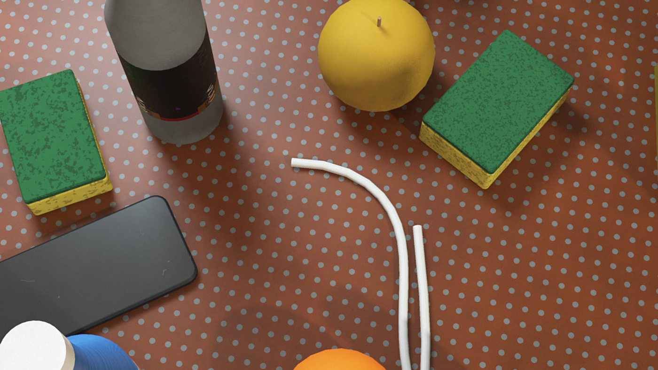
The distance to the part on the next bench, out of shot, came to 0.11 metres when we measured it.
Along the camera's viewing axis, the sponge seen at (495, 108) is 0.7 metres out.
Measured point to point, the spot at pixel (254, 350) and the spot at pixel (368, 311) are 0.08 metres apart.
